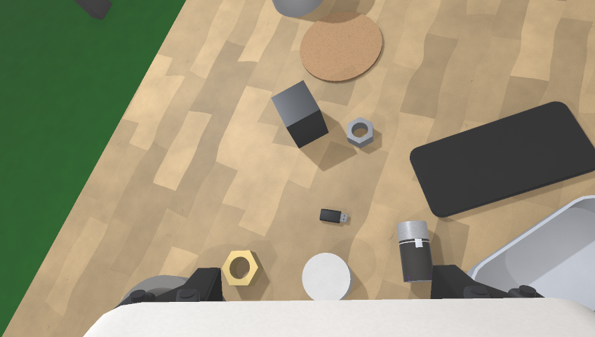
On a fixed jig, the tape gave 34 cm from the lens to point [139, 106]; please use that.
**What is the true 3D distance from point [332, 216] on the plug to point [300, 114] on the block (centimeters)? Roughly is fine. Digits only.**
7

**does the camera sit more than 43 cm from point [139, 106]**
nope

